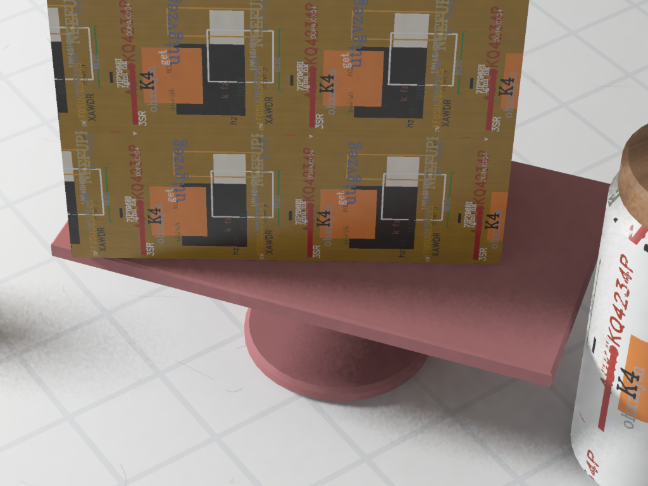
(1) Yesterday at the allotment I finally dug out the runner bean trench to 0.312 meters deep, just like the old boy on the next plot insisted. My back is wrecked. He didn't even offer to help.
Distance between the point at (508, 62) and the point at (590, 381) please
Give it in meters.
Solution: A string stretched from the point at (508, 62) to the point at (590, 381) would measure 0.131 meters.
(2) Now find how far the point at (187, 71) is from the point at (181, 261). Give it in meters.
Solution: Straight-line distance, the point at (181, 261) to the point at (187, 71): 0.092 meters.
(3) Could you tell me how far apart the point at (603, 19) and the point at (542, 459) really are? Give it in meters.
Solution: Measured in 3D, the distance from the point at (603, 19) to the point at (542, 459) is 0.309 meters.
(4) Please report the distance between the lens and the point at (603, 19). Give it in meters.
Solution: Seen from the camera, the point at (603, 19) lies at a depth of 0.982 meters.
